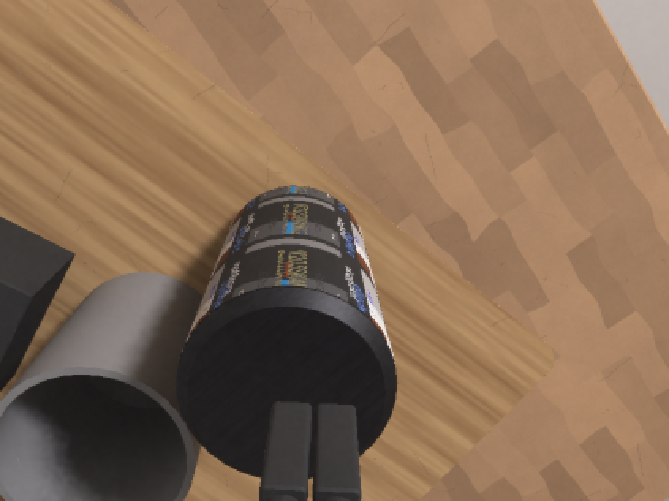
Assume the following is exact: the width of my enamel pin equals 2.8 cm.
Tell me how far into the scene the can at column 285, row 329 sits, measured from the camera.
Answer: ~17.5 cm
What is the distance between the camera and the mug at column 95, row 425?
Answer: ~29.5 cm
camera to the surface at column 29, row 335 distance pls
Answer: ~29.1 cm
